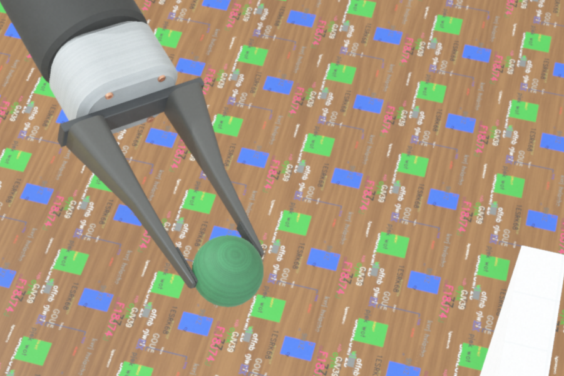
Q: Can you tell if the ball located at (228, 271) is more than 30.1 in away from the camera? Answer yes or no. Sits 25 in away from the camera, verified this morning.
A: no
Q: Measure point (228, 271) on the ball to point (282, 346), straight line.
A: 44.4 in
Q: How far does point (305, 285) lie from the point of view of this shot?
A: 71.1 in
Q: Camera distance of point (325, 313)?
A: 70 in
